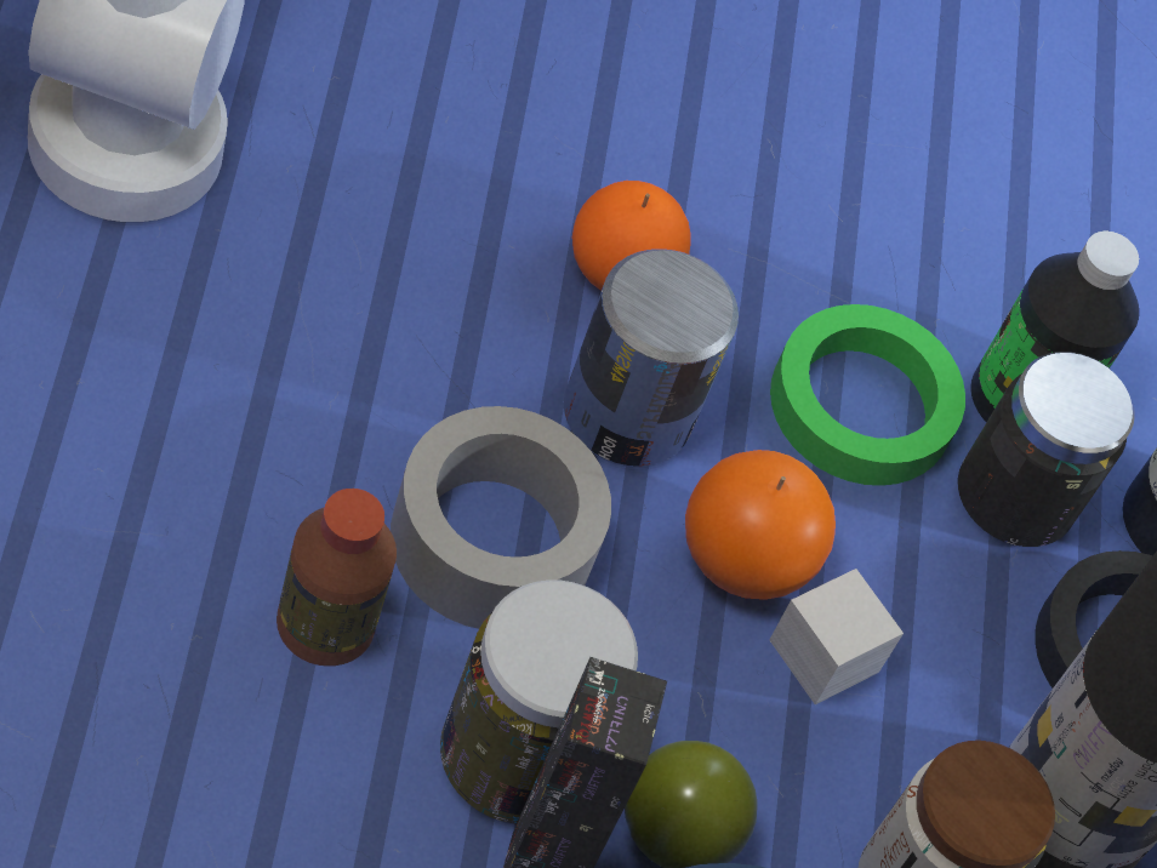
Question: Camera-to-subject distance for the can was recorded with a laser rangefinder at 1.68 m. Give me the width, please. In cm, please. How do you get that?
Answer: Distance from the camera = 168.0 cm (your figure)
Edge pixels: (586, 334), (712, 381)
Apparent span = √((712 − 586)² + (381 − 334)²) = 134 px
Focal length ≈ 2710 px
Real span = distance from the camera × apparent span / focal length = 168.0 × 134 / 2710 = 8.3 cm
